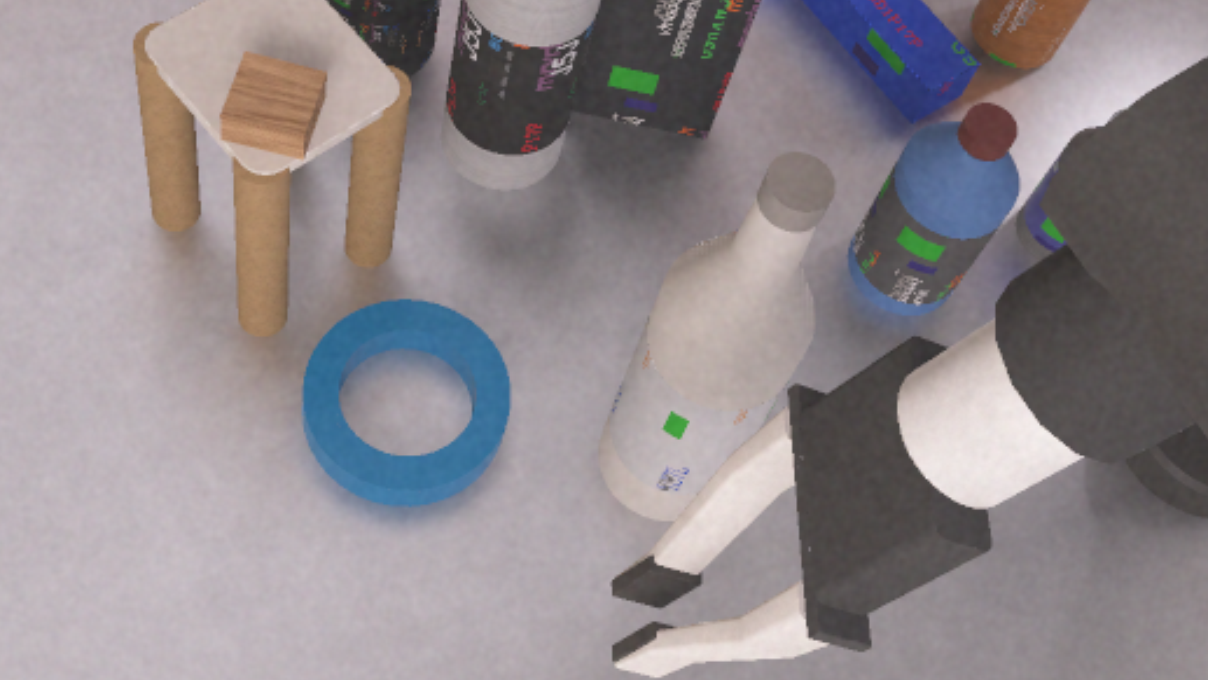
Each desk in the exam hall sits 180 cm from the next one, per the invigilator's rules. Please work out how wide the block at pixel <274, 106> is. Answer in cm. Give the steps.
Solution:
Depth ≈ 82.9 cm
Opposite edges: (230, 94), (318, 116)
Size in pixels = √((318 − 230)² + (116 − 94)²) = 91 px
Focal length ≈ 1700 px
Physical size = depth × size in pixels ÷ focal length = 82.9 × 91 ÷ 1700 = 4.4 cm
